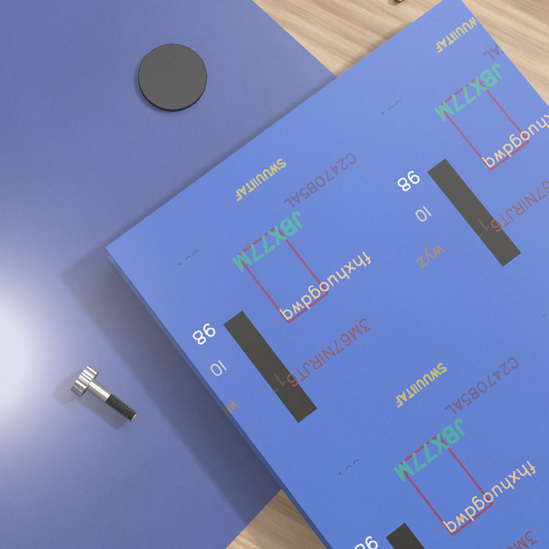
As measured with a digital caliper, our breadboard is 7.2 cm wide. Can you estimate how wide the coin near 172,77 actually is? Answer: 2.1 cm
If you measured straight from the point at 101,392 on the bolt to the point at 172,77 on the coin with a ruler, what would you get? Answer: 10 cm
